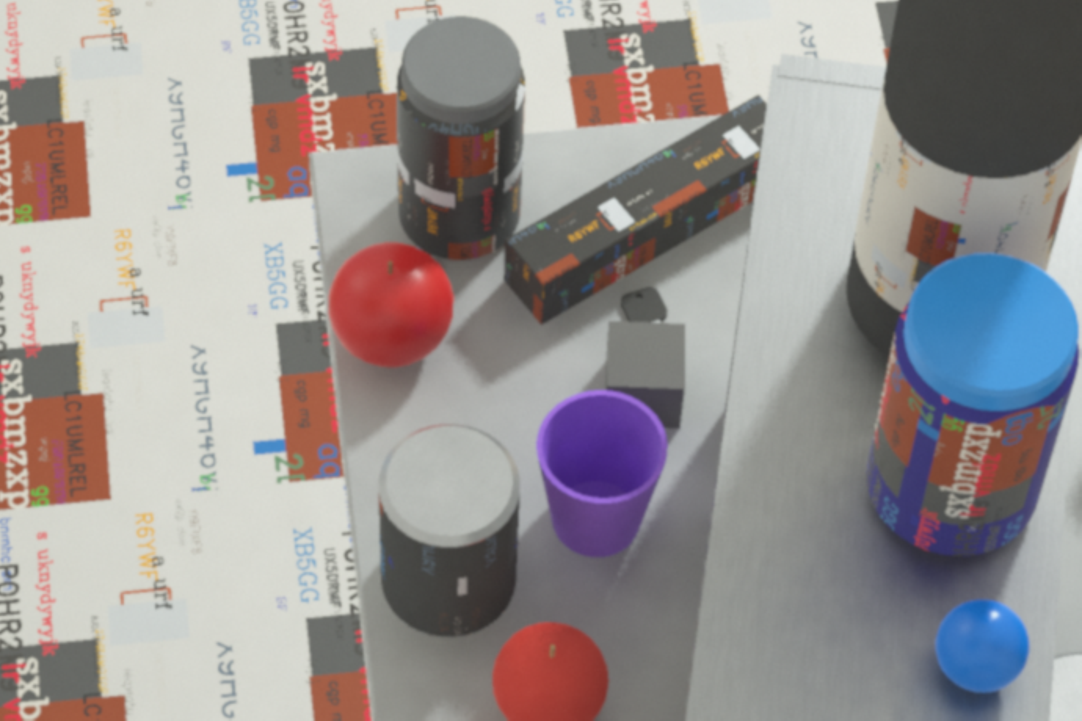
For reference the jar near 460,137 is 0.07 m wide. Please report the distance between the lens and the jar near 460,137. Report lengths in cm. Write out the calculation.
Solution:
Real size ~ 7.0 cm, as given
Opposite edges: (397, 137), (522, 137)
Size in the image = 522 - 397 = 125 px
Focal length ~ 3420 px
Distance from the camera = focal length * real size / size in the image = 3420 * 7.0 / 125 = 191.5 cm
